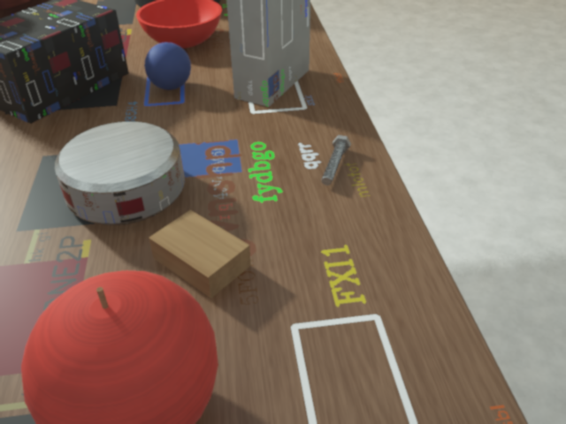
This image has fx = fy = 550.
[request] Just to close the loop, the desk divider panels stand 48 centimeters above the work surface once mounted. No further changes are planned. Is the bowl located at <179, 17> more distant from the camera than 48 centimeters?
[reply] Yes.
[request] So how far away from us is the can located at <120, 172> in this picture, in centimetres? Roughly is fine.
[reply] 36 centimeters.
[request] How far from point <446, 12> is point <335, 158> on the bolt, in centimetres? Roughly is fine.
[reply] 252 centimeters.
